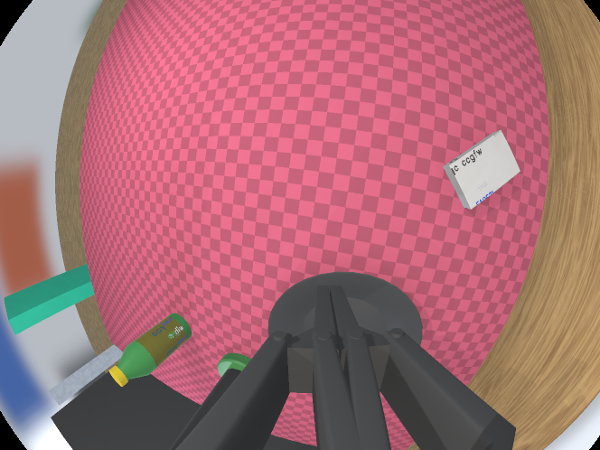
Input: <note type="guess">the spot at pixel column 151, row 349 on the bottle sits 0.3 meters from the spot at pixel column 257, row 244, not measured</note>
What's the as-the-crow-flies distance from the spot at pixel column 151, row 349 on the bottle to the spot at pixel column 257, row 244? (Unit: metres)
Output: 0.236
